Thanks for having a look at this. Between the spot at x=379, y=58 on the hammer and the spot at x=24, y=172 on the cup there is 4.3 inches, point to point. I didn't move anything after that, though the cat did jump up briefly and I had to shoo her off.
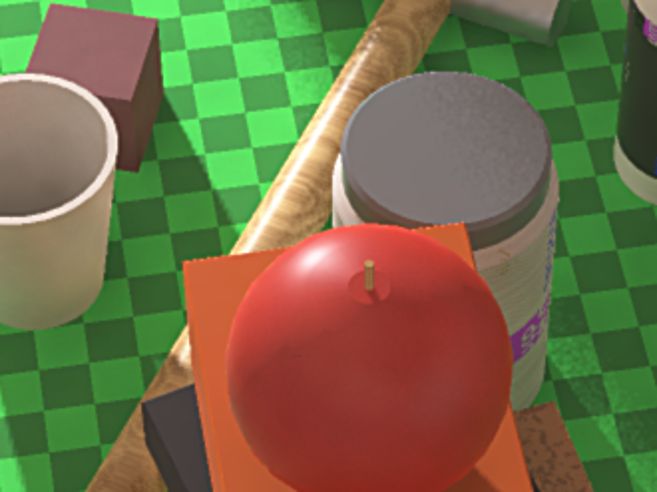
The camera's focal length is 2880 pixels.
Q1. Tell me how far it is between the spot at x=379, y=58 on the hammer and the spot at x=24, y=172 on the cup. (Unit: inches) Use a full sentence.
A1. In the real scene, the spot at x=379, y=58 on the hammer and the spot at x=24, y=172 on the cup are separated by 4.3 inches, point to point.

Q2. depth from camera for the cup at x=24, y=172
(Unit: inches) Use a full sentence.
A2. The z-distance from the camera to the cup at x=24, y=172 is 31.6 inches.

